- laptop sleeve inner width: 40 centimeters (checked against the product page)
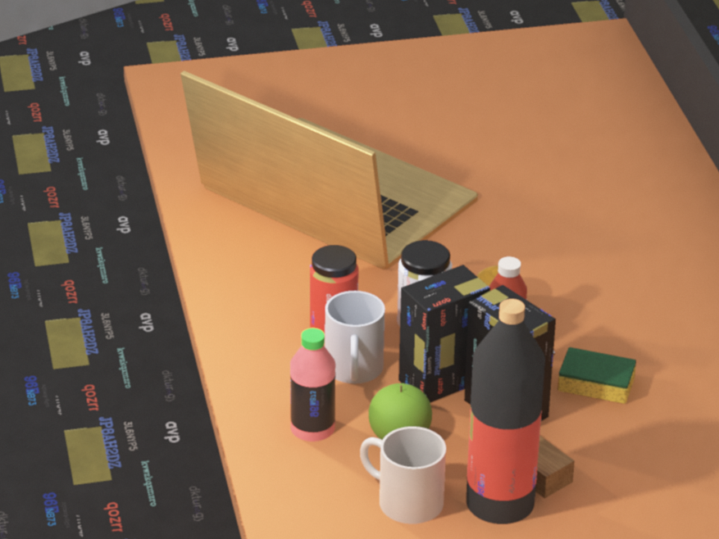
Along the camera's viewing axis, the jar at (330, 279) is 325 centimeters out.
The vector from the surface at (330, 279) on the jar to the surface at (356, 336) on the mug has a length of 11 centimeters.
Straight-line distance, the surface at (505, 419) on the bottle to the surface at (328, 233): 66 centimeters.
